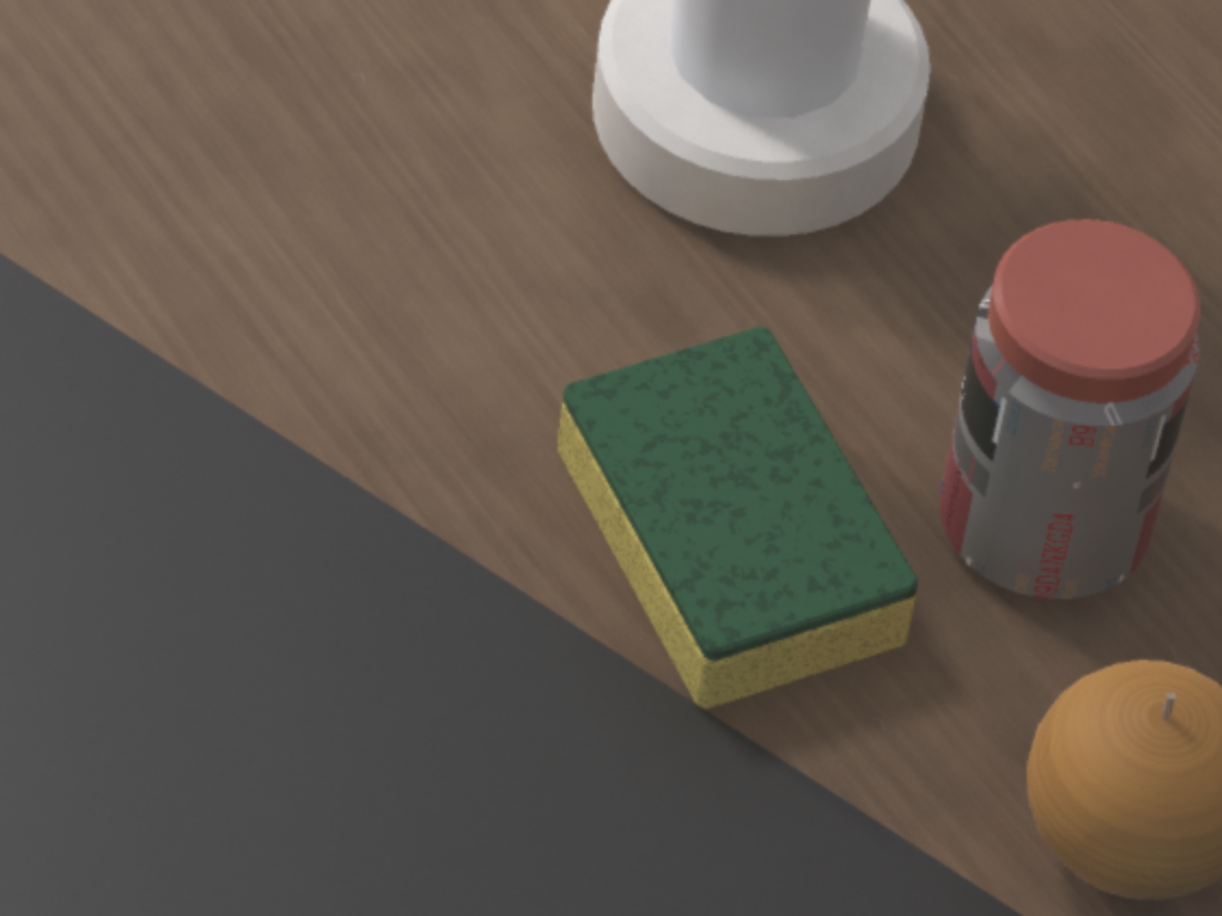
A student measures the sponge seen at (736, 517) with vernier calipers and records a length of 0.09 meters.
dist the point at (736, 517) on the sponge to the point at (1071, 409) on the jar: 0.09 meters
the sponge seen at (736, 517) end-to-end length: 0.09 meters
